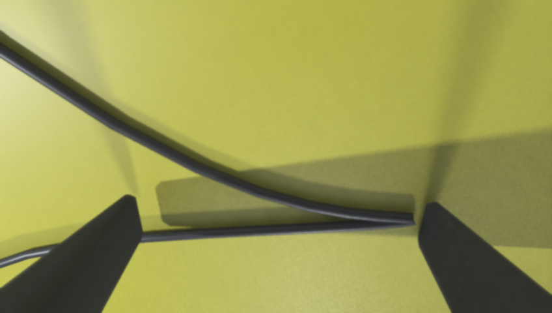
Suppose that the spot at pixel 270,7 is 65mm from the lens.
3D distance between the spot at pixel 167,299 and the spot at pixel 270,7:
92mm
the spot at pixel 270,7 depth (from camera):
65mm
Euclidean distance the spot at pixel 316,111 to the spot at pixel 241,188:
26mm
